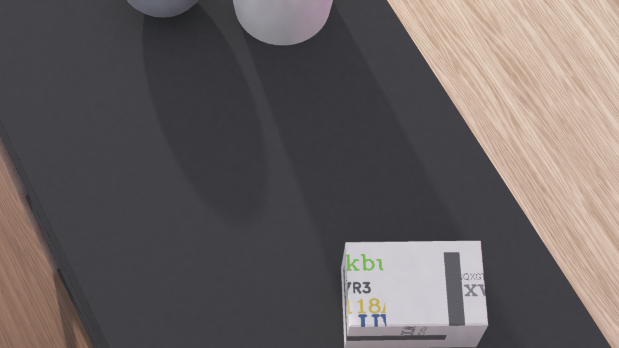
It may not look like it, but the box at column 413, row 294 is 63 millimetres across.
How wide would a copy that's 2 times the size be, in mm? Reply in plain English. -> That would be 126 millimetres.
